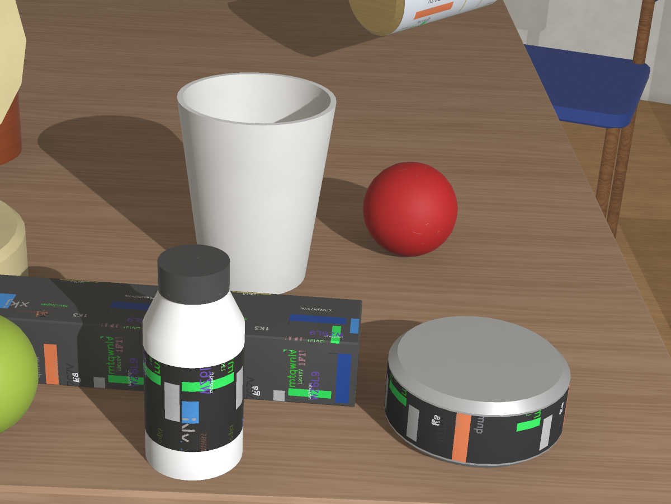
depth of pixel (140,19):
46 inches
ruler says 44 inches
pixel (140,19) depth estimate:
44 inches
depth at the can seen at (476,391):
20.3 inches
